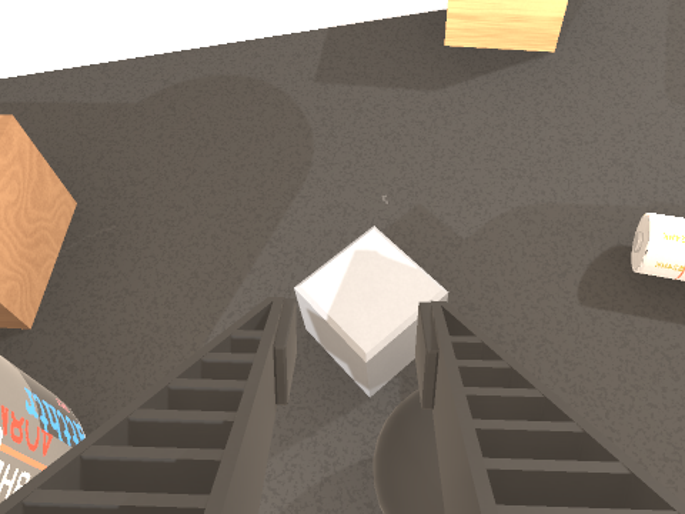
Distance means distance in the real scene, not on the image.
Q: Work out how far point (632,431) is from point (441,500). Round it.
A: 3 in.
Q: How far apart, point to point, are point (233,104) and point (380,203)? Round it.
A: 3 in.
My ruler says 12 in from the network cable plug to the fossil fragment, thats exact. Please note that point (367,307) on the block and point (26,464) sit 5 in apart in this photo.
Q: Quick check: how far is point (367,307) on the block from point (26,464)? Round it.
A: 5 in.
